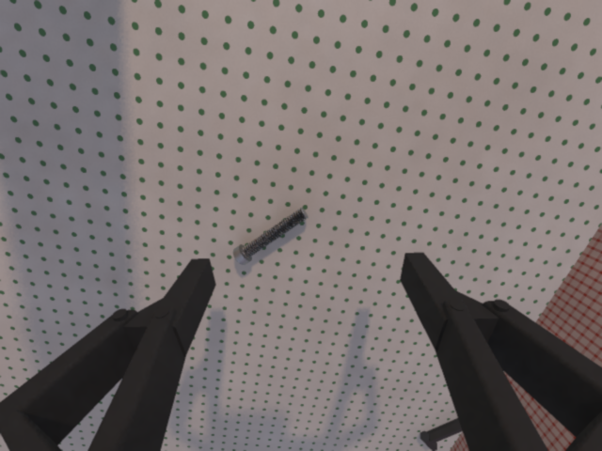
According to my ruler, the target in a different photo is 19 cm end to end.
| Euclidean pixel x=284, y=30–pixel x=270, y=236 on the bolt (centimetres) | 11 |
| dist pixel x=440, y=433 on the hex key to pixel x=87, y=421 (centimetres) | 32 |
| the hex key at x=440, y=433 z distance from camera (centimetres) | 24 |
